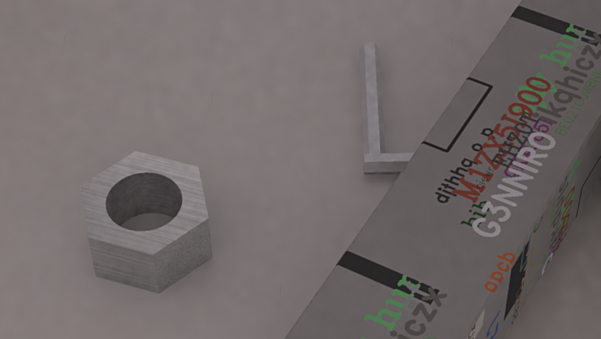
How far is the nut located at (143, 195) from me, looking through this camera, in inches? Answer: approx. 19.8 inches
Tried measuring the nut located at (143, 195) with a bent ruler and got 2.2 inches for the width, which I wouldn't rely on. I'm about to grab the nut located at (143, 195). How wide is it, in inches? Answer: approx. 1.5 inches
